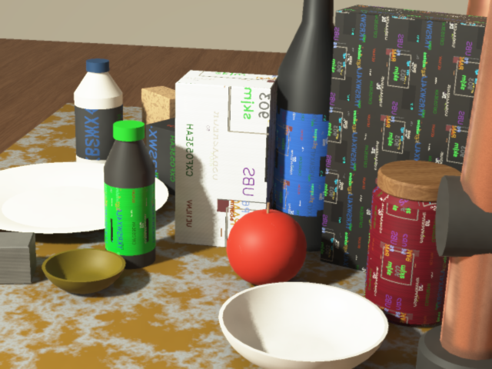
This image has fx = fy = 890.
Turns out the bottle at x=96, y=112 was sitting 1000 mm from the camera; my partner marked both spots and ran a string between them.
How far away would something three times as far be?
3000 mm
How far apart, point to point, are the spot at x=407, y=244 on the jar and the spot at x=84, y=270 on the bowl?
approximately 275 mm
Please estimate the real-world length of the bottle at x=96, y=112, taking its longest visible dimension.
approximately 119 mm
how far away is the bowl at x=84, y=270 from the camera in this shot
approximately 754 mm
